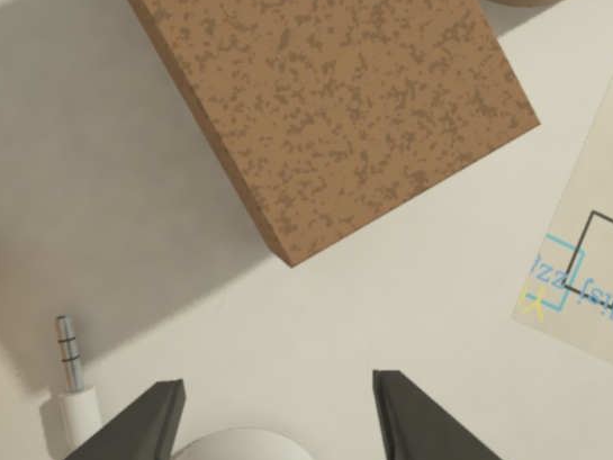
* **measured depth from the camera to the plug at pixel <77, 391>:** 208 mm
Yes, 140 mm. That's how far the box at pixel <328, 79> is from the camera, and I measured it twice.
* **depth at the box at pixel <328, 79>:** 140 mm
